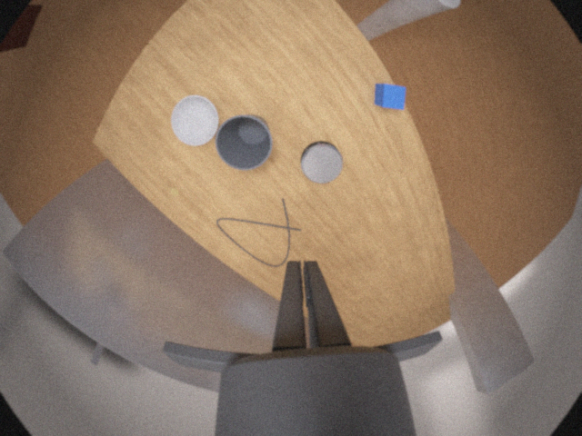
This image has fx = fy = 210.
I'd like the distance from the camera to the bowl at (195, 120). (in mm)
367
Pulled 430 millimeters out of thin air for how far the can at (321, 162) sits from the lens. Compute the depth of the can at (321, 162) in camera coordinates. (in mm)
395
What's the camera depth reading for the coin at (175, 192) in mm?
465
